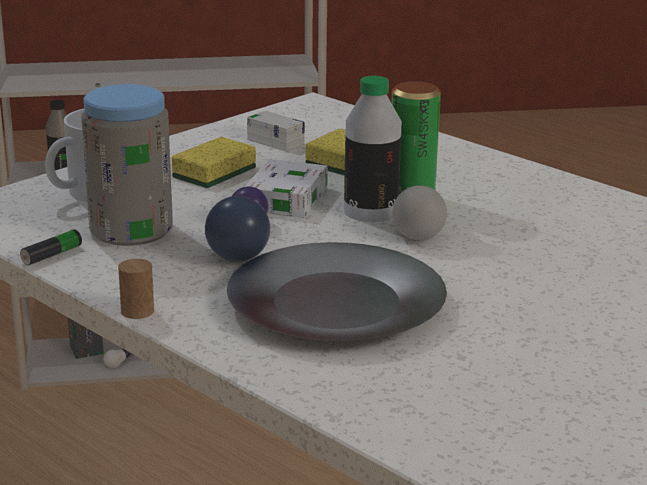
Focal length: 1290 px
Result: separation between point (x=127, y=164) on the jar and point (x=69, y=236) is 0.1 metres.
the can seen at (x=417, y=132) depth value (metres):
1.41
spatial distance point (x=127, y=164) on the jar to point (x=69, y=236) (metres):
0.1
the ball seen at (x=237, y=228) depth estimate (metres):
1.28
